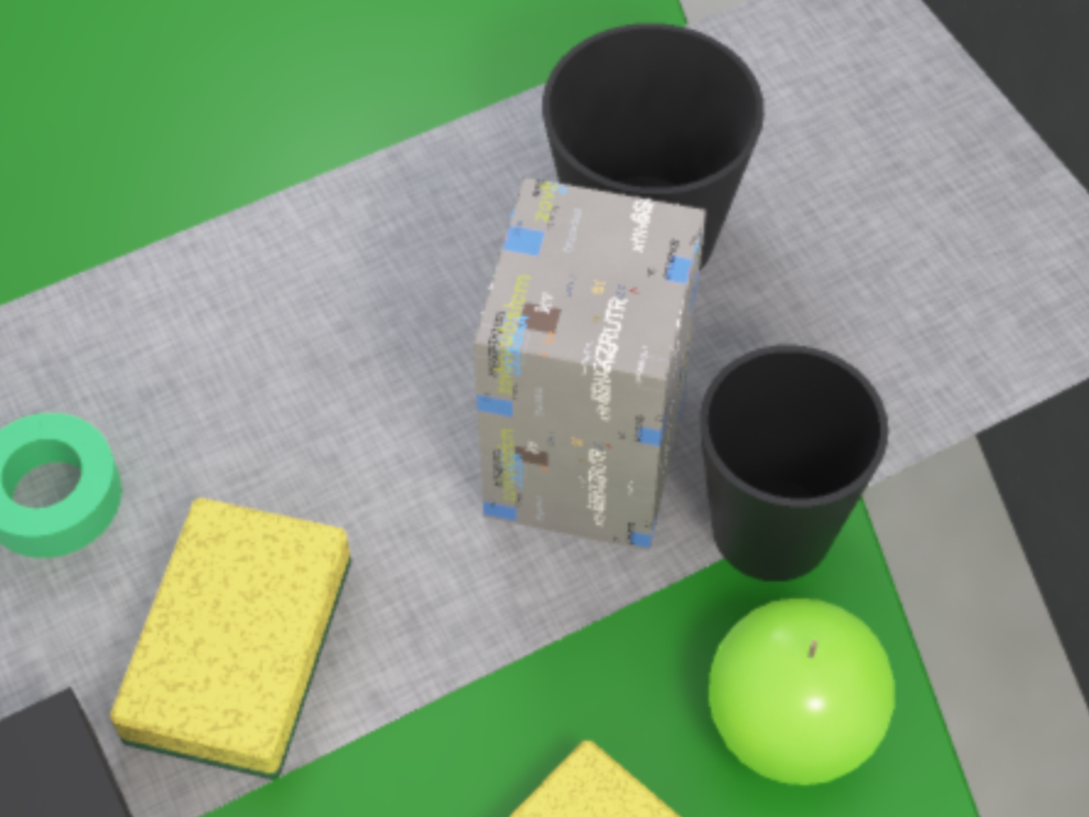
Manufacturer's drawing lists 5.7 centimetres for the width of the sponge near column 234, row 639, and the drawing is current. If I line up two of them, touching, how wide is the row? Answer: 11.4 centimetres.
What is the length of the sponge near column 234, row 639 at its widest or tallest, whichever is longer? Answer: ~8.4 centimetres.
